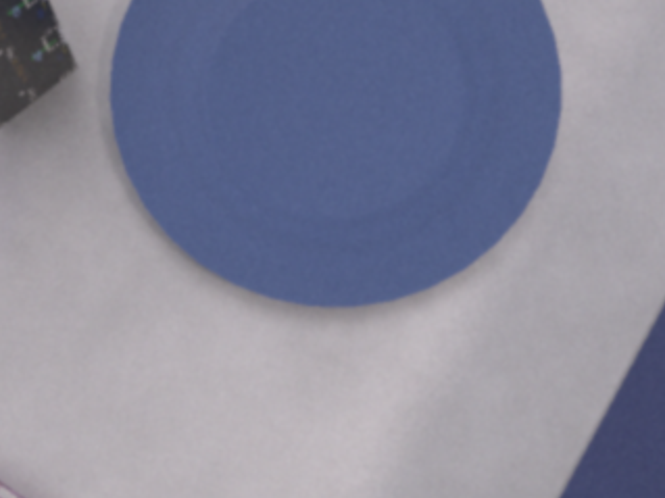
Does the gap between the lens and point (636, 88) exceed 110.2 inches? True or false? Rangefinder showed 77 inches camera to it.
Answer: false
